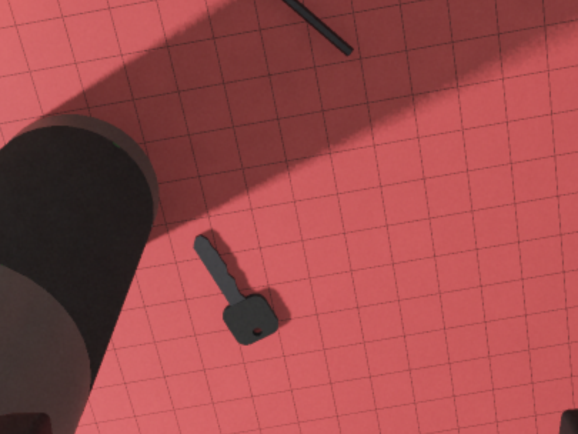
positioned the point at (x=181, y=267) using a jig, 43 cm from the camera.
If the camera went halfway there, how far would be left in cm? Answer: 21.5 cm
